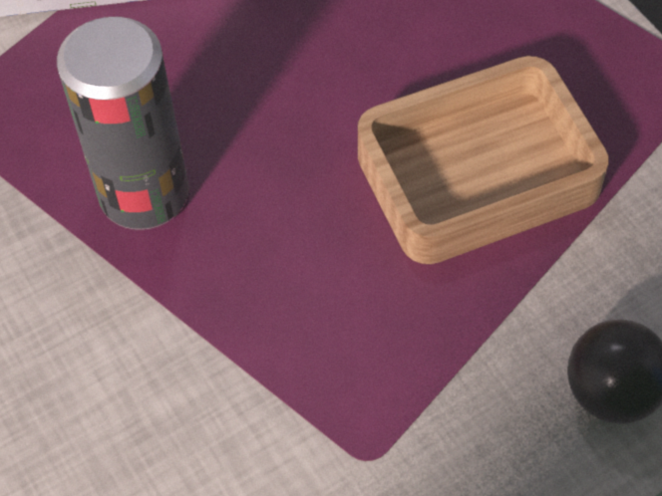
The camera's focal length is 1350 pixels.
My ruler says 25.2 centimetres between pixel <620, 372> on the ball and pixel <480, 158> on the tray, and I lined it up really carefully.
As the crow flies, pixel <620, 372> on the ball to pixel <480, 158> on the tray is 25.2 centimetres.
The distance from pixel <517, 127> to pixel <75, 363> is 41.4 centimetres.
